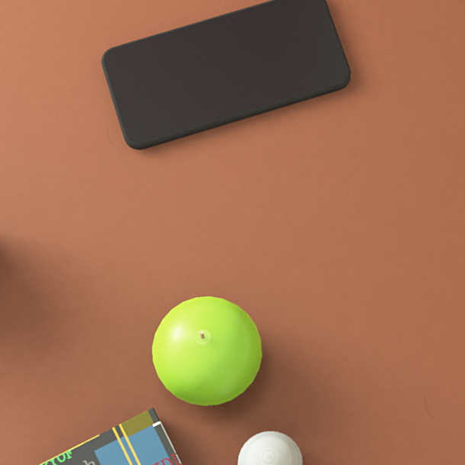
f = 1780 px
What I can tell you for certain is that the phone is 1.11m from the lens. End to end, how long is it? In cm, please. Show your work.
Depth ≈ 111.0 cm (your figure)
Edges: (113, 102), (337, 35)
Span in the image = sqrt((337 - 113)^2 + (102 - 35)^2) = 234 px
Real span = depth * span in the image / focal length = 111.0 * 234 / 1780 = 14.6 cm
